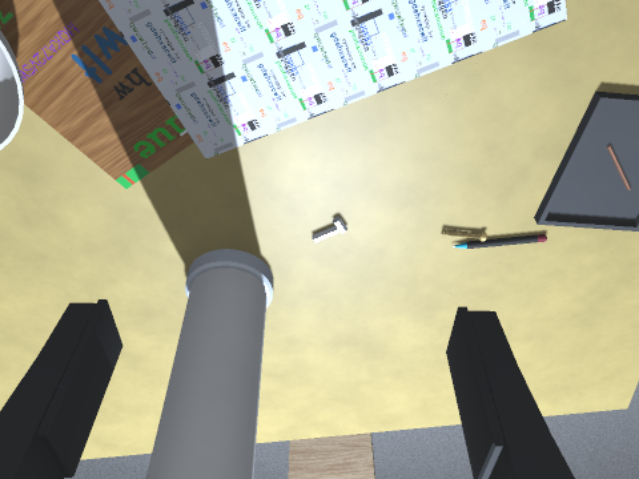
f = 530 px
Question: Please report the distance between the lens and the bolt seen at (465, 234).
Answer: 50.7 centimetres.

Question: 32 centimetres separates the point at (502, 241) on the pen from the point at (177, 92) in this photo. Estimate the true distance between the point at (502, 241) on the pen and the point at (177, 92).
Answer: 32 centimetres.

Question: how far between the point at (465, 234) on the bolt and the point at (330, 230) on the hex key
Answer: 12.6 centimetres.

